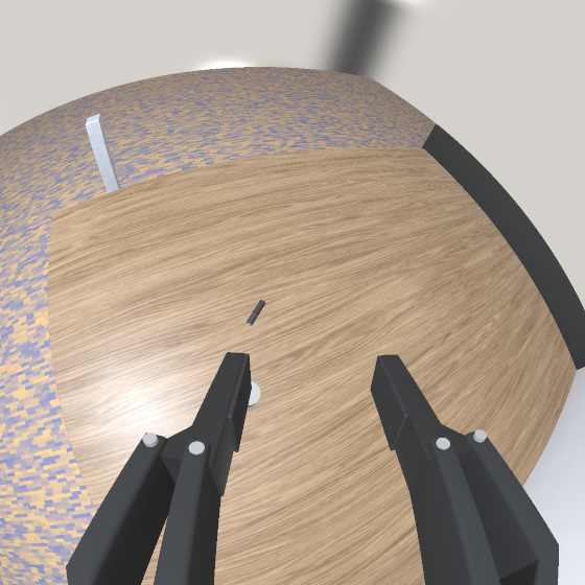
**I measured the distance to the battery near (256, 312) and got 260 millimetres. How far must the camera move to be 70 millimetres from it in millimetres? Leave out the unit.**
190

